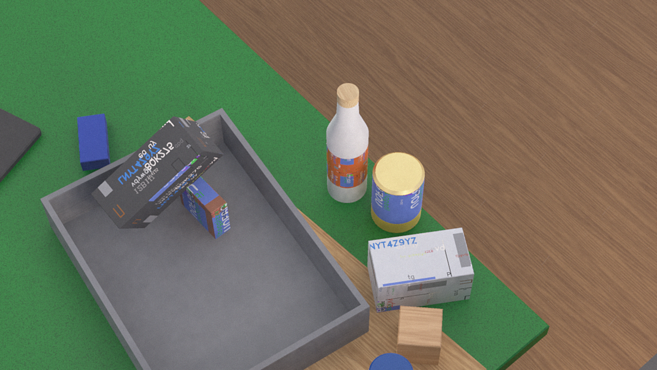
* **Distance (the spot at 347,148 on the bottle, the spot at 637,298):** 3.9 feet
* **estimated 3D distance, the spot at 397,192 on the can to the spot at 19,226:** 1.9 feet
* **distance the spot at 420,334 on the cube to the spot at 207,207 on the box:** 1.2 feet
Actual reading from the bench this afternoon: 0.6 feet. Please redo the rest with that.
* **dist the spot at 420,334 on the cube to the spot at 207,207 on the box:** 0.6 feet
